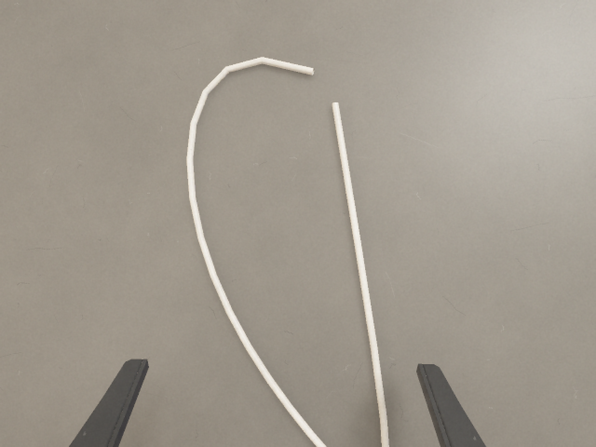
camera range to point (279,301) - 0.191 m
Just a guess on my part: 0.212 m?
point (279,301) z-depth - 0.191 m
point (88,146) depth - 0.215 m
